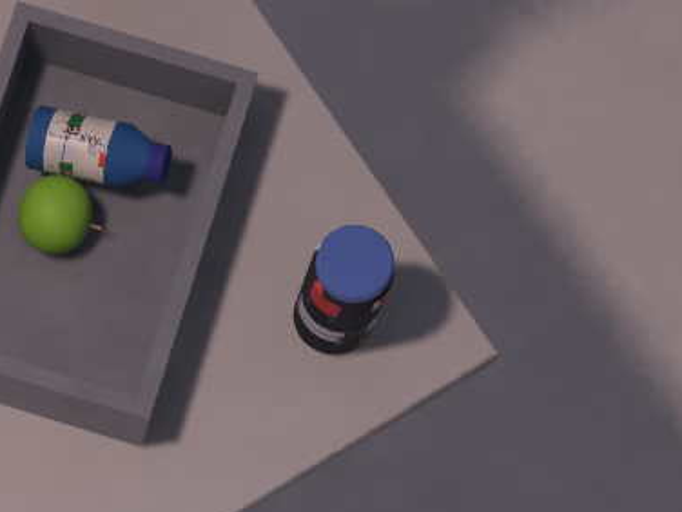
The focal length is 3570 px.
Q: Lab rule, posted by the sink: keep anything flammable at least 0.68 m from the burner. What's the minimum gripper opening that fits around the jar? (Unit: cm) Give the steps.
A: Depth ≈ 273.0 cm
Edge pixels: (307, 274), (381, 304)
Span in pixels = √((381 − 307)² + (304 − 274)²) = 80 px
Actual span = depth × span in pixels ÷ focal length = 273.0 × 80 ÷ 3570 = 6.1 cm
